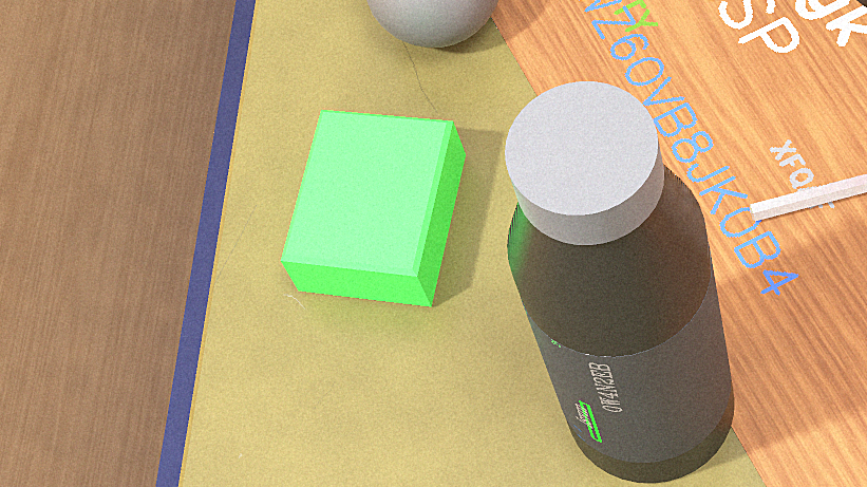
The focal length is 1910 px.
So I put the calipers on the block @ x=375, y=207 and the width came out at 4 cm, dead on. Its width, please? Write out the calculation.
True size = 4.0 cm (from the question)
There's nothing to calculate: the width is 4.0 cm.
